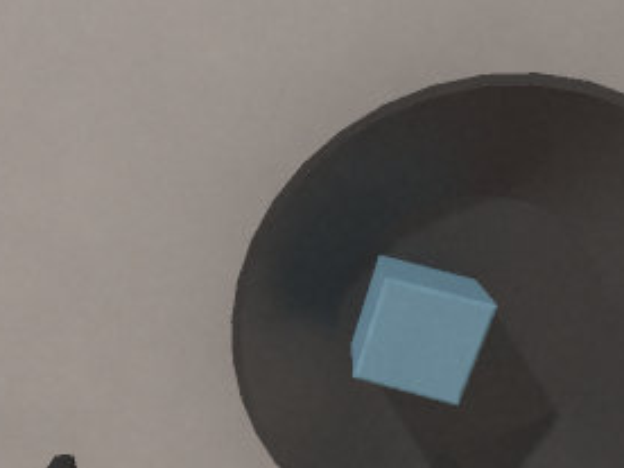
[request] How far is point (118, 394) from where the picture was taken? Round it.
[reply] 22 centimetres
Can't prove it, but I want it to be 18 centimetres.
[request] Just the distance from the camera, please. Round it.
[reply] 22 centimetres
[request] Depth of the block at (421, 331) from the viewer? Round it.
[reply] 18 centimetres
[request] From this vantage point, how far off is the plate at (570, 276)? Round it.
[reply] 20 centimetres
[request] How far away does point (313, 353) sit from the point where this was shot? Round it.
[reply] 21 centimetres
